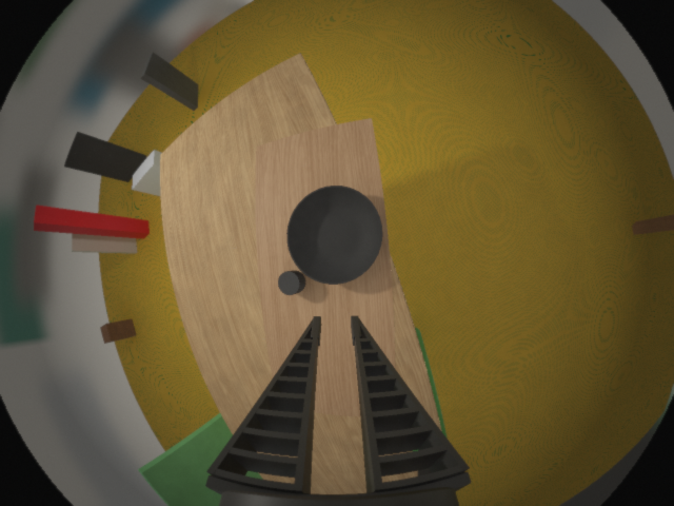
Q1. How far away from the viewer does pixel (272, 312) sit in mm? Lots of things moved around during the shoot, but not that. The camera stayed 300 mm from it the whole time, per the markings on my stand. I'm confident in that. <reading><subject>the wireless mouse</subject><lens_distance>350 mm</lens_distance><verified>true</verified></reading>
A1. 300 mm

